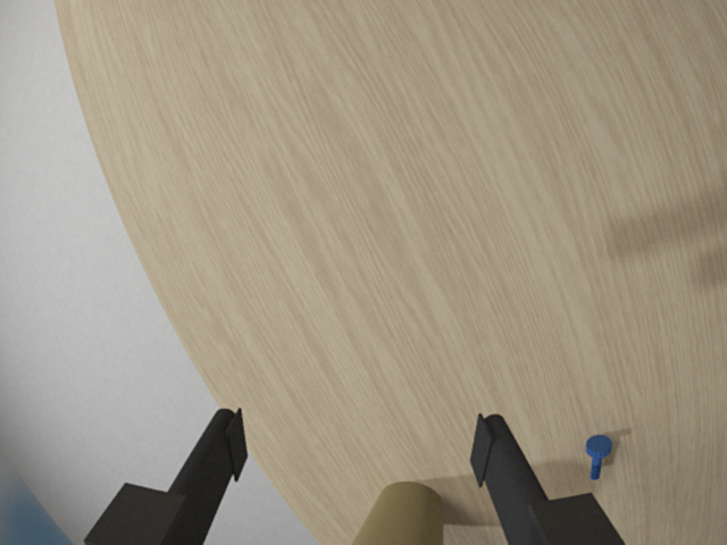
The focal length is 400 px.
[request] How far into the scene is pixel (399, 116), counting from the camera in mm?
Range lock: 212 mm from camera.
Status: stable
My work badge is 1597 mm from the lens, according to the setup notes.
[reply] 212 mm
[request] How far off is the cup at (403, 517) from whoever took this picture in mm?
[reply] 244 mm
